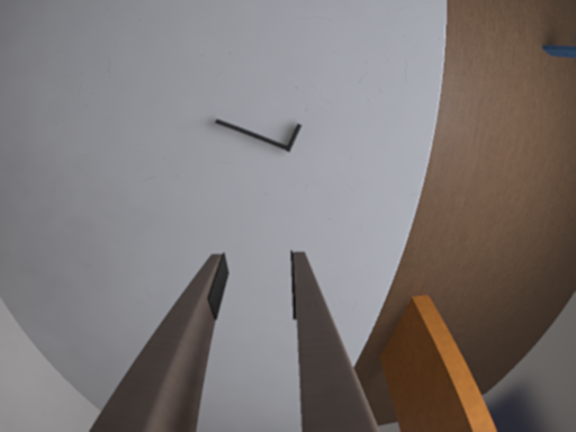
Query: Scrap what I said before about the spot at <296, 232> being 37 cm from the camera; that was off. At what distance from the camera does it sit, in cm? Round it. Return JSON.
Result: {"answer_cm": 25}
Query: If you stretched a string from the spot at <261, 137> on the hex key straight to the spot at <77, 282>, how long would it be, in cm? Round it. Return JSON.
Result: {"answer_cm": 35}
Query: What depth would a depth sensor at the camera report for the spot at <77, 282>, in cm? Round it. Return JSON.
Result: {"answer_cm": 29}
